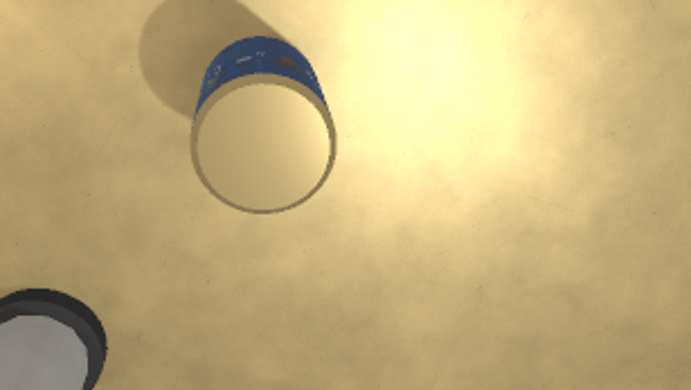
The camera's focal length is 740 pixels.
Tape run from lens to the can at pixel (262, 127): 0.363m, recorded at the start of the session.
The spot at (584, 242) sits 0.538m from the camera.
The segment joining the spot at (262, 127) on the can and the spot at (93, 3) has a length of 0.154m.
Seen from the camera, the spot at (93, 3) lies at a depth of 0.435m.
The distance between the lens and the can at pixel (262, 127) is 0.363m.
